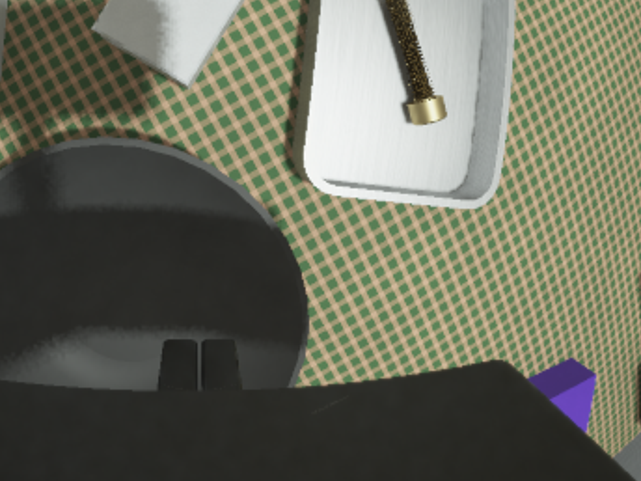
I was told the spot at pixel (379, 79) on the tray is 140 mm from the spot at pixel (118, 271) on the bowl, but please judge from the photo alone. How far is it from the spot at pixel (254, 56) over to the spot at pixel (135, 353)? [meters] 0.163
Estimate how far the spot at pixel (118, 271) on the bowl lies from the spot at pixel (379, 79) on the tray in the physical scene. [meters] 0.161
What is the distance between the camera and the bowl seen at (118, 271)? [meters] 0.226
